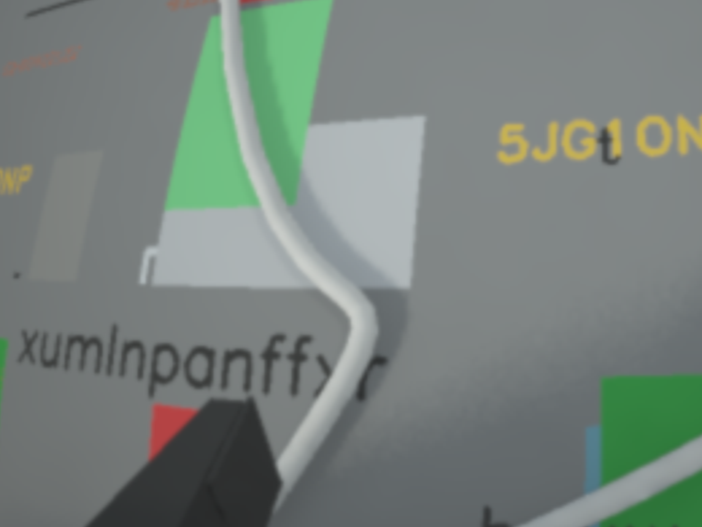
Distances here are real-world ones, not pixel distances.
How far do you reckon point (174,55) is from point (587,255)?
12.4 centimetres

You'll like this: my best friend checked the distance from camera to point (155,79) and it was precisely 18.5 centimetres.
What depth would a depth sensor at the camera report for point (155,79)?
18.5 centimetres

